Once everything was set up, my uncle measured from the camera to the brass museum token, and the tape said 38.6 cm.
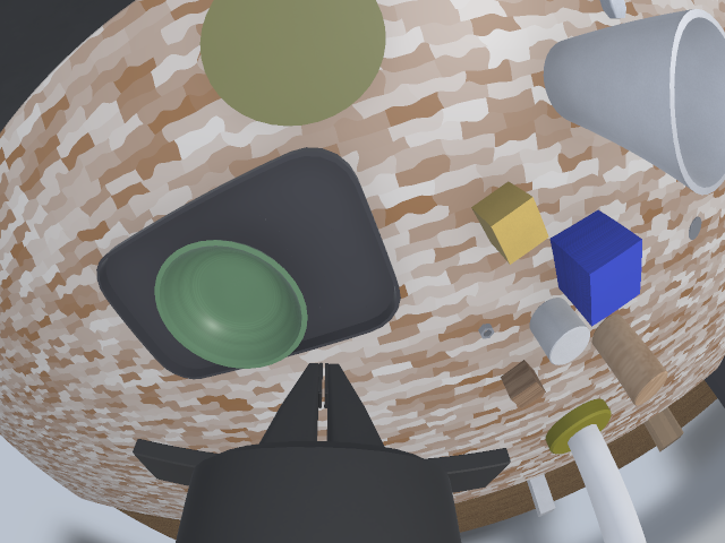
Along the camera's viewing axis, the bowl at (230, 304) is 18.6 cm out.
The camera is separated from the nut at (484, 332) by 21.6 cm.
